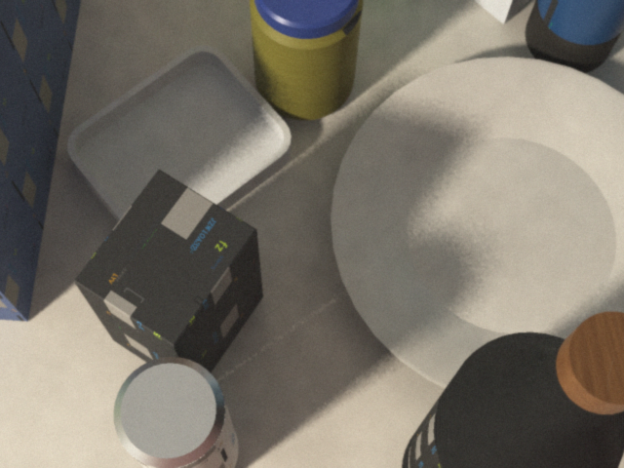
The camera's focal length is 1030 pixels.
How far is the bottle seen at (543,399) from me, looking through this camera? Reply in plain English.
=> Along the camera's viewing axis, the bottle seen at (543,399) is 36.2 centimeters out.
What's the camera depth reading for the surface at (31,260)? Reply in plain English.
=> The depth of the surface at (31,260) is 63.2 centimeters.
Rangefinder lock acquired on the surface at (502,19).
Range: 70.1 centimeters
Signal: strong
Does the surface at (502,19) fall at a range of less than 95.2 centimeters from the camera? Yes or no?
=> Yes.
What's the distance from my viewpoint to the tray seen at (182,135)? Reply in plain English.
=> The distance between the lens and the tray seen at (182,135) is 67 centimeters.
